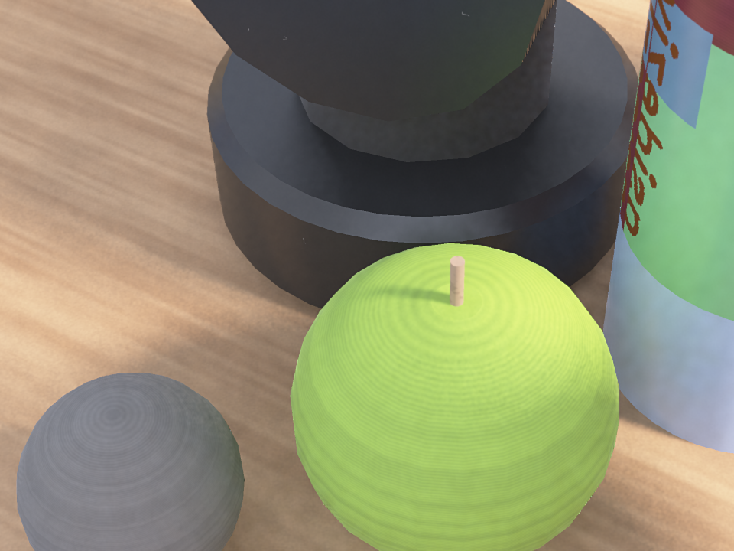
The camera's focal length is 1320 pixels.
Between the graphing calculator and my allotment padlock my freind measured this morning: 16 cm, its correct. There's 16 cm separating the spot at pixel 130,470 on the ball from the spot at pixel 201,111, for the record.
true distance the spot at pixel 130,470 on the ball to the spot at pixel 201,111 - 16 cm
